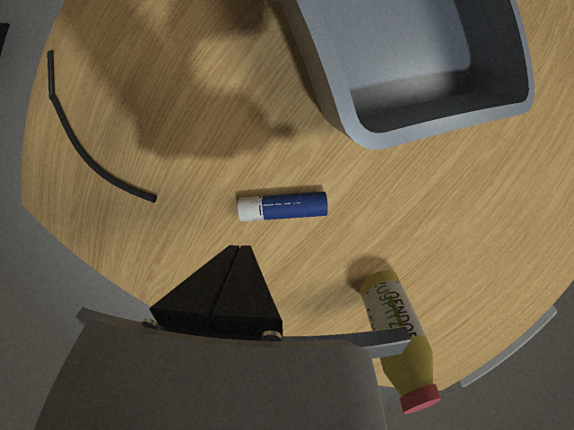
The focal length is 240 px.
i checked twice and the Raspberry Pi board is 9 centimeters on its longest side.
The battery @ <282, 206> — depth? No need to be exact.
About 17 centimeters.
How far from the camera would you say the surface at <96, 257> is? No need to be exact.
About 22 centimeters.
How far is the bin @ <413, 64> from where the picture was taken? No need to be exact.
About 13 centimeters.
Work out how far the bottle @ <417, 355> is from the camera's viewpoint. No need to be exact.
About 14 centimeters.
